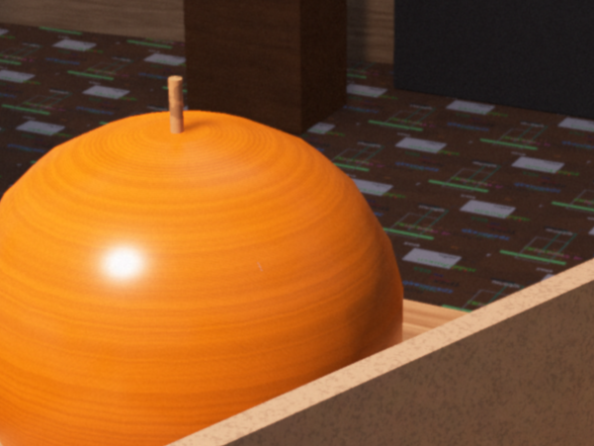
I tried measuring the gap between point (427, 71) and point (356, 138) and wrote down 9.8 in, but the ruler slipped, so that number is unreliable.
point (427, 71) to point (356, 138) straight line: 8.7 in.
